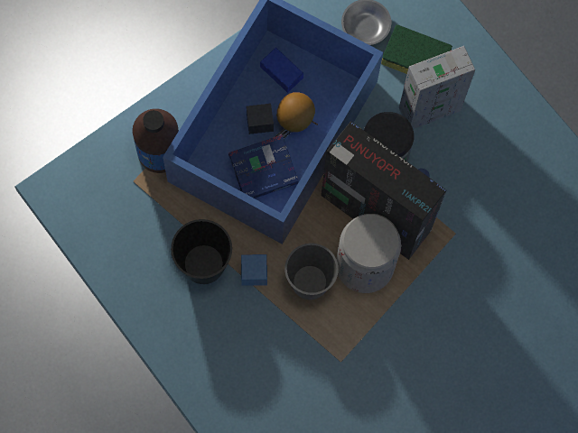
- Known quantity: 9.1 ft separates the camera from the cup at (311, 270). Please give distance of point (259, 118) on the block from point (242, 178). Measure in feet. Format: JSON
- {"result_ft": 0.4}
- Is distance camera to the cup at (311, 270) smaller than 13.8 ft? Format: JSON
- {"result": true}
